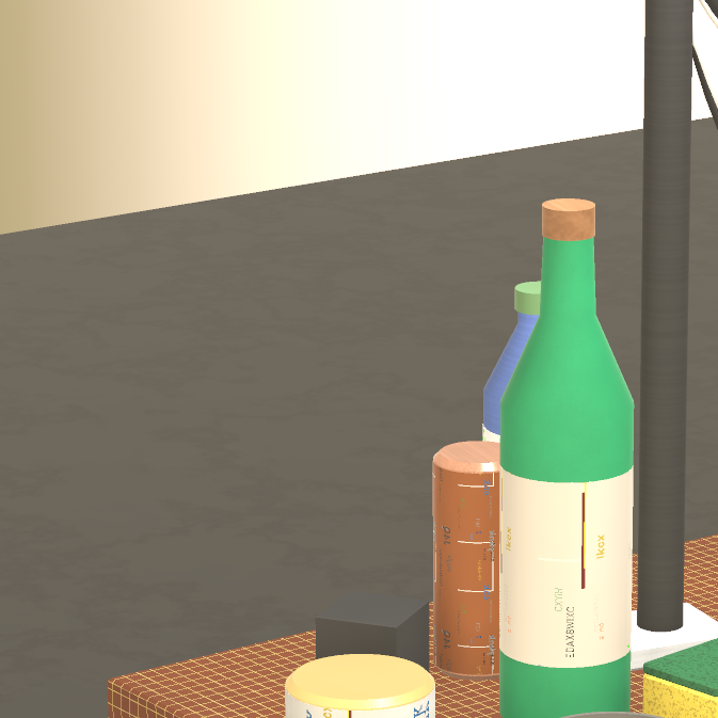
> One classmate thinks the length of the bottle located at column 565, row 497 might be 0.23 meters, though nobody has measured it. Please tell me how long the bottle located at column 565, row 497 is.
0.3 meters
